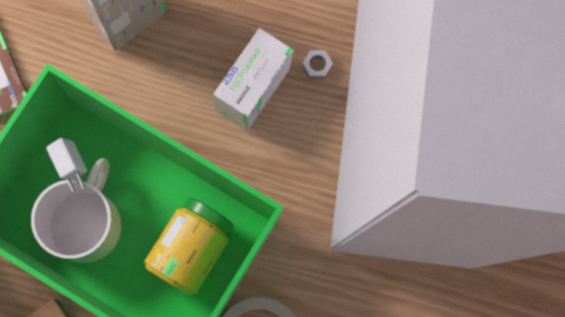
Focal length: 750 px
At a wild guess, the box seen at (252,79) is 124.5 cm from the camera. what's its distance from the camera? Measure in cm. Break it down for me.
Actual size ≈ 10.9 cm
Endpoints: (227, 117), (279, 41)
Apparent size = √((279 − 227)² + (117 − 41)²) = 92 px
Depth = focal length × actual size ÷ apparent size = 750 × 10.9 ÷ 92 = 88.9 cm
